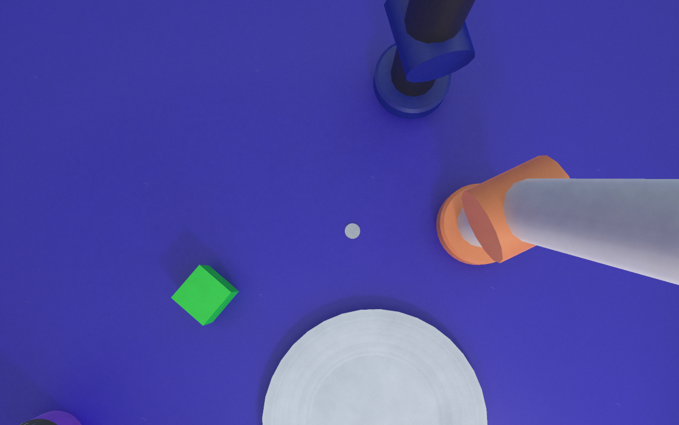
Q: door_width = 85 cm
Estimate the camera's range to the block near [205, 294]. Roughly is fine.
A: about 66 cm
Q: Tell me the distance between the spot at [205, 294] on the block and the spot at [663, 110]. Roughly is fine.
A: about 63 cm
